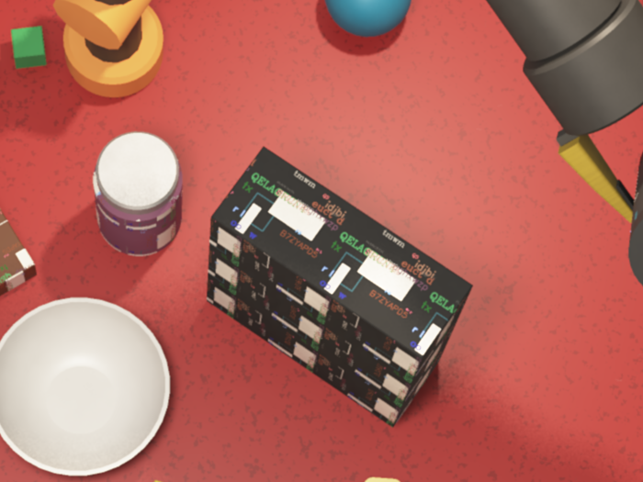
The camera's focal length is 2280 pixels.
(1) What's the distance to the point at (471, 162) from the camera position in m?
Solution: 1.73
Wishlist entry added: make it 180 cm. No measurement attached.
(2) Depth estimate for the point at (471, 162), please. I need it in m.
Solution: 1.73
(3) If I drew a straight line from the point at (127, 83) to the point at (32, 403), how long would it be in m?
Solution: 0.25
